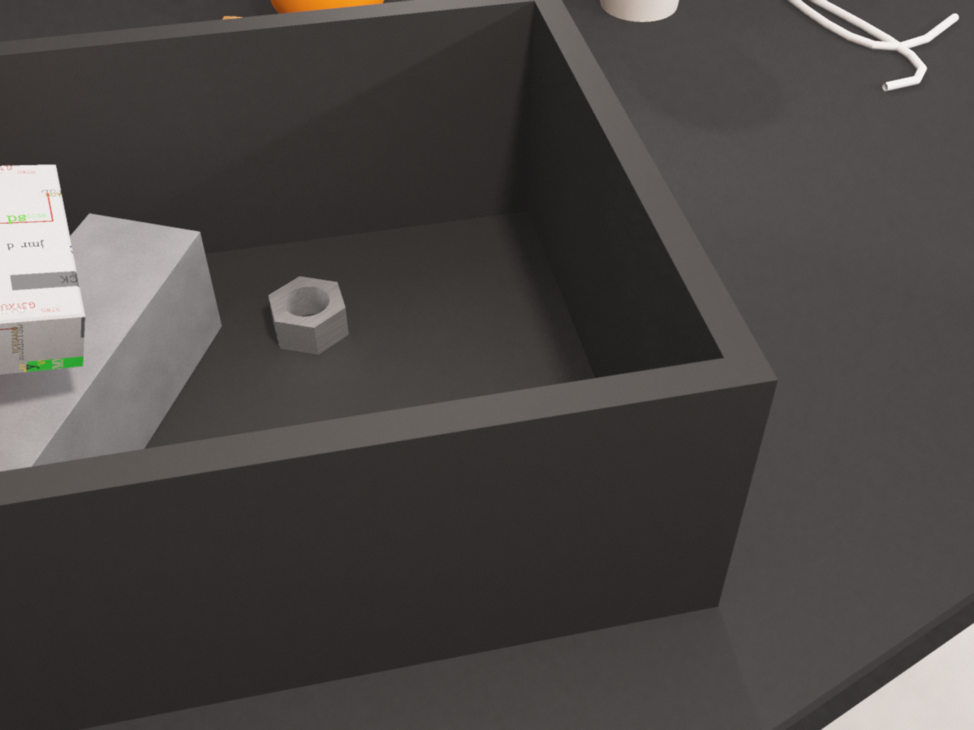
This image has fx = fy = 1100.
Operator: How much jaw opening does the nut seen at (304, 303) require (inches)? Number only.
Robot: 1.3
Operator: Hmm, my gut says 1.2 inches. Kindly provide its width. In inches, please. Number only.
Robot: 1.3
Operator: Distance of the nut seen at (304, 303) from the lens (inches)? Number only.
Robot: 20.2
